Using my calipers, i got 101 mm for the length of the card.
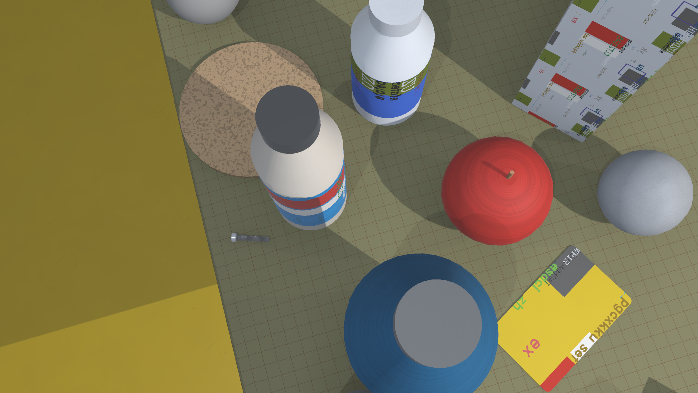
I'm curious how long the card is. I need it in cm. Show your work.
True size: about 10.1 cm (given)
There's nothing to calculate: the length is 10.1 cm.
